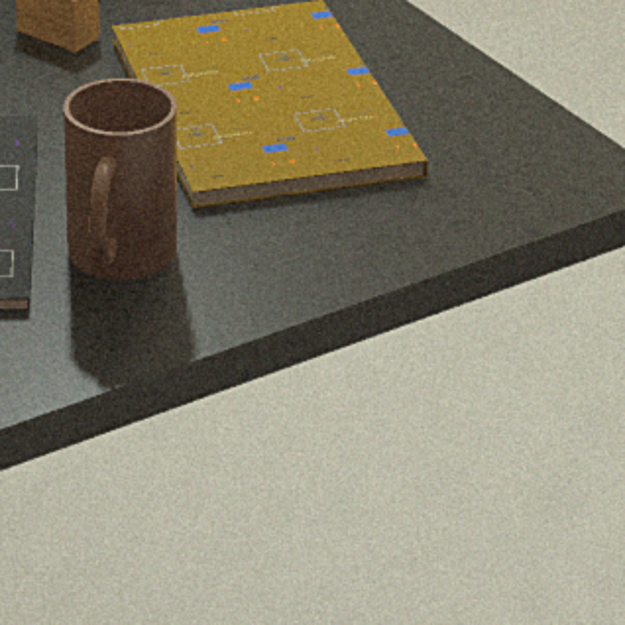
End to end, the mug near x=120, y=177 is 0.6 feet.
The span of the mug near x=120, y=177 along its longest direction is 0.6 feet.
